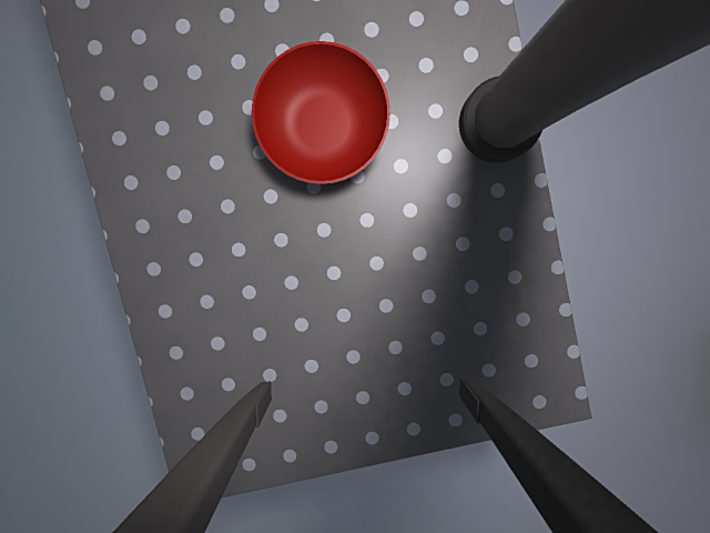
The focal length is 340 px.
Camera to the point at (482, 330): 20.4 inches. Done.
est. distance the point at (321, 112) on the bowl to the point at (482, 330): 15.7 inches
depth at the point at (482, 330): 20.4 inches
